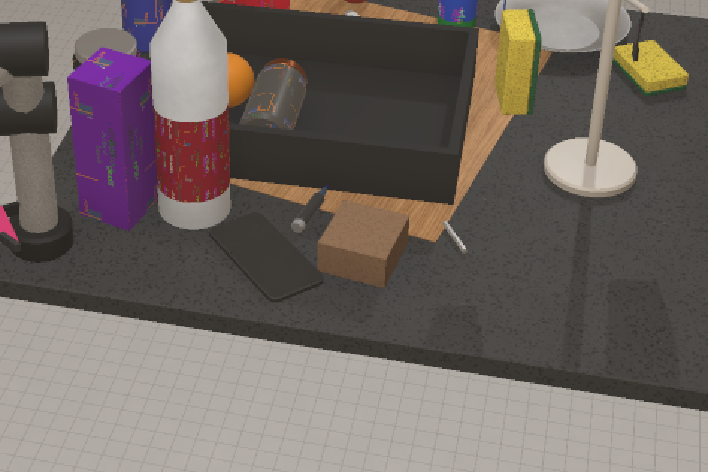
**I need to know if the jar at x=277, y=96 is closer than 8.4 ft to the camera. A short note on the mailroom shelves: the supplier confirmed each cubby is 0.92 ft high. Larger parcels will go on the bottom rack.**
Yes

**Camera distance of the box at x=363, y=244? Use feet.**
Approximately 5.6 ft

